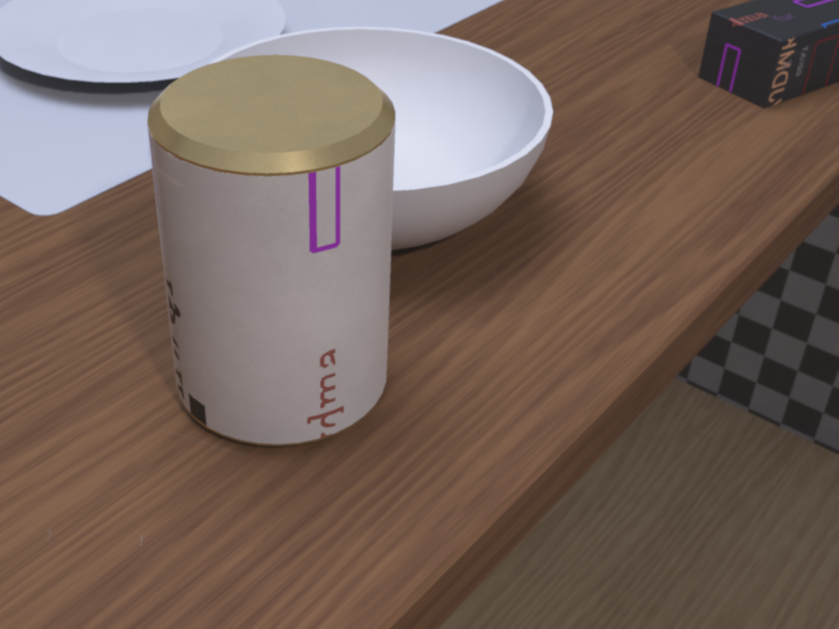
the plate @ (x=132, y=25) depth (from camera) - 63.7 cm.
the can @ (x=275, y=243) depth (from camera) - 30.7 cm.
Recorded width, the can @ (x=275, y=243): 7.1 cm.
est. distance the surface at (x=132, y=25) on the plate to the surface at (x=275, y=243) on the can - 37.9 cm.
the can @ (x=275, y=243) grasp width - 7.1 cm.
